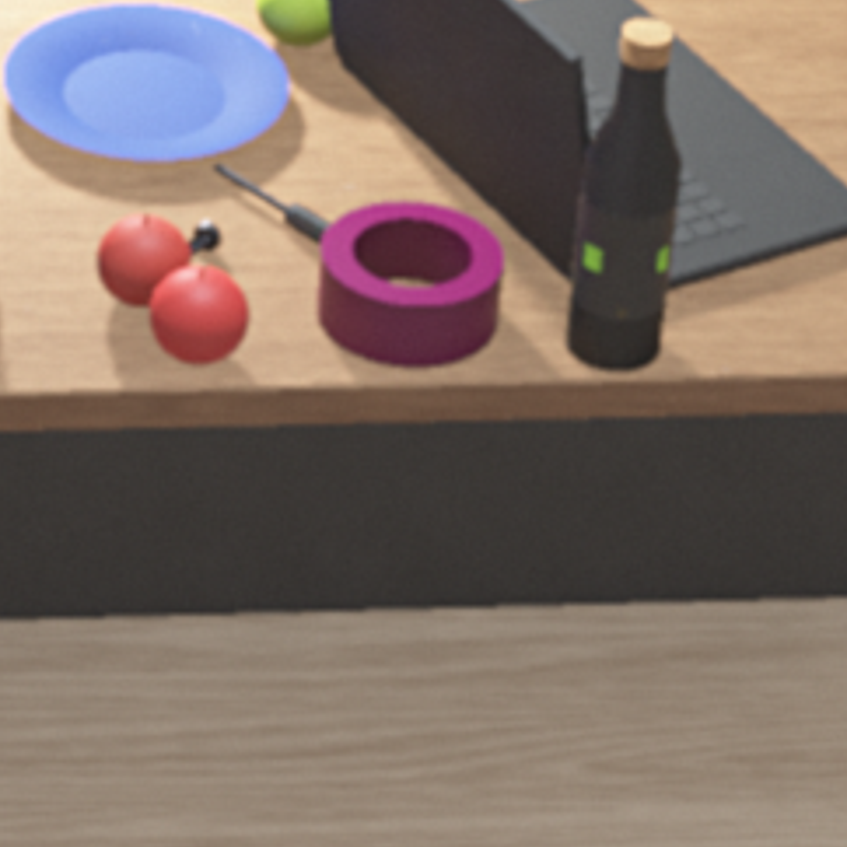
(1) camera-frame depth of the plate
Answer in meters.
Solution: 3.94 m
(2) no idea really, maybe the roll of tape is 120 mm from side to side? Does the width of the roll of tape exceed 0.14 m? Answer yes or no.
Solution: no
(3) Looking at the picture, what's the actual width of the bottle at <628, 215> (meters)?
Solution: 0.06 m
